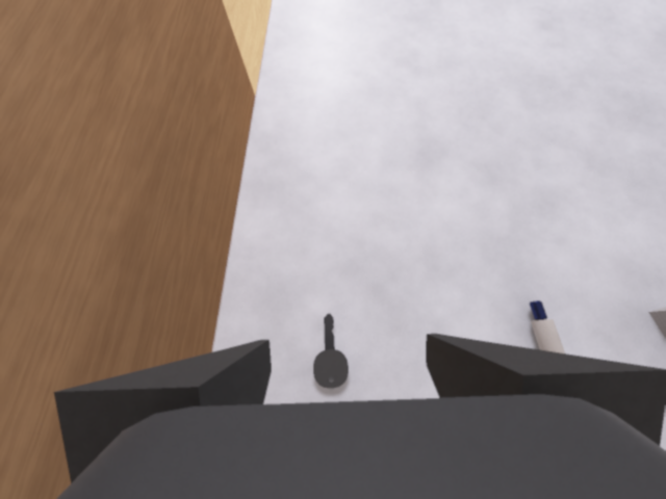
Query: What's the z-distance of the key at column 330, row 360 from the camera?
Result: 0.19m
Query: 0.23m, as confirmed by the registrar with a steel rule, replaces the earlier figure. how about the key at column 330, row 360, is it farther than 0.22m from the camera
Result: yes
